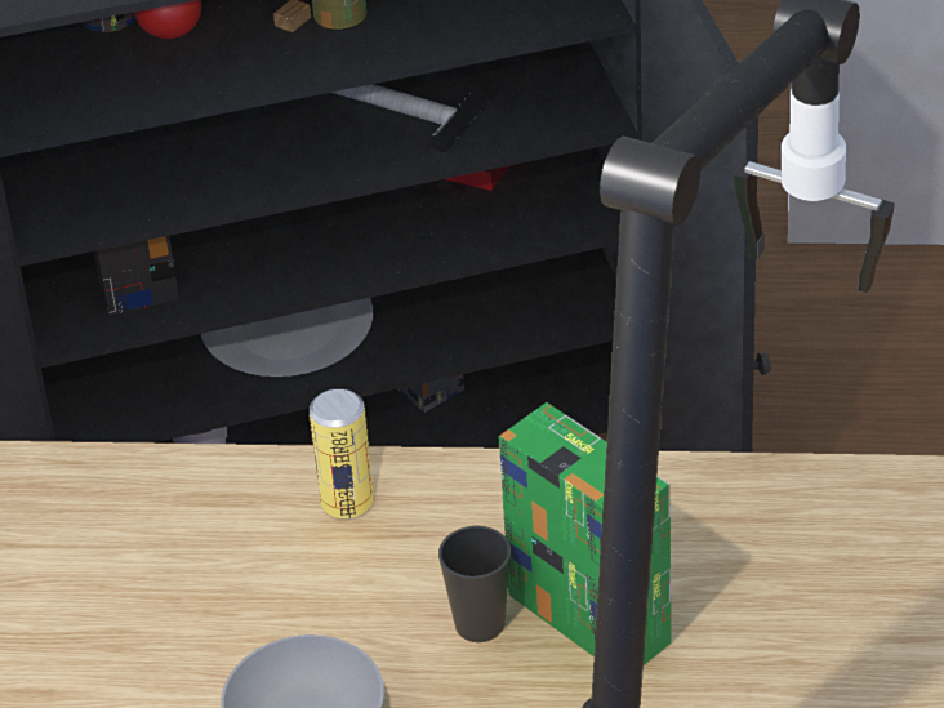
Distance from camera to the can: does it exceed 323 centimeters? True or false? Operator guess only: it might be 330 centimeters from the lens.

false

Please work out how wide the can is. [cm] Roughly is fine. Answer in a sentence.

It's about 5 centimeters across.

